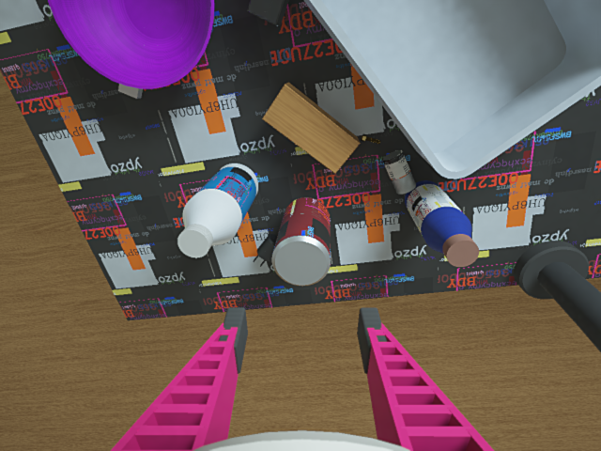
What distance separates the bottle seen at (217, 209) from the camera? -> Estimated at 33.8 centimeters.
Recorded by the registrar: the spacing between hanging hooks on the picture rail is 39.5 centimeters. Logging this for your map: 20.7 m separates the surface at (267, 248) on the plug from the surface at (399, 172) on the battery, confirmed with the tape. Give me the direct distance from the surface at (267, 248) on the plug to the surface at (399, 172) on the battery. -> About 20.7 centimeters, going by the photo. Is 20.7 m a typo?
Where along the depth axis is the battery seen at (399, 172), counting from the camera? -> Somewhere near 41.4 centimeters.
